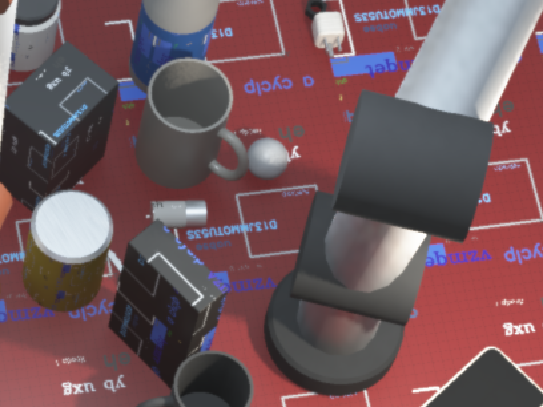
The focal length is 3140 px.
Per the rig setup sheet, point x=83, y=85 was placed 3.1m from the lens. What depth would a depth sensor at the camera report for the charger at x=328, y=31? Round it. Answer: Depth: 3.3m.
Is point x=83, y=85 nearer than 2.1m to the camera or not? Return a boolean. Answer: false
